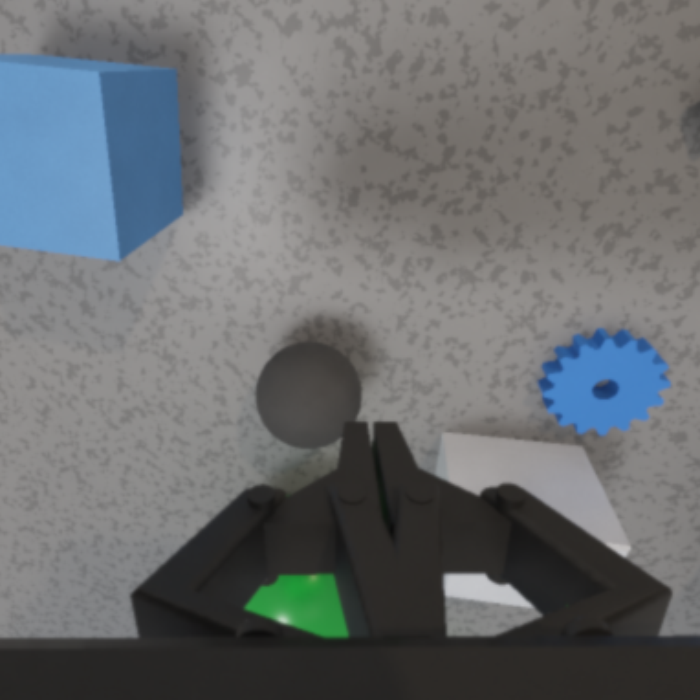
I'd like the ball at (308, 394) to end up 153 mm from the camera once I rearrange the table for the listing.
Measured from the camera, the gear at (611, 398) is 191 mm away.
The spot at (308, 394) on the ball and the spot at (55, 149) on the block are 102 mm apart.
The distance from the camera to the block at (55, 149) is 119 mm.
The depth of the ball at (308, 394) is 167 mm.
